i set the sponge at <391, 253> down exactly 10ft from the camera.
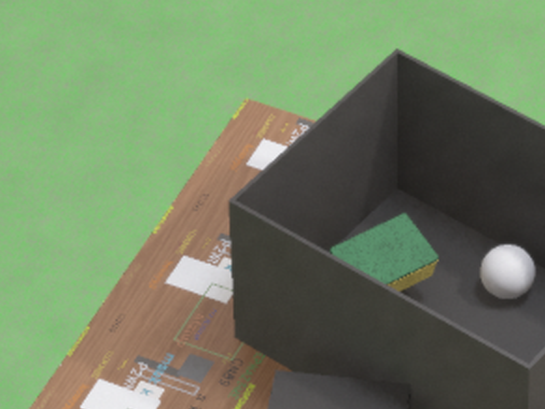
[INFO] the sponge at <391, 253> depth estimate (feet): 10
